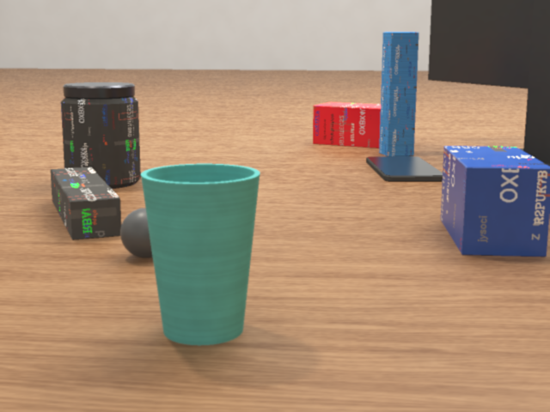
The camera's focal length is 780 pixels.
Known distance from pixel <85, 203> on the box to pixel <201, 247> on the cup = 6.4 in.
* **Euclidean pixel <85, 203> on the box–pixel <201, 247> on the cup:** 6.4 in
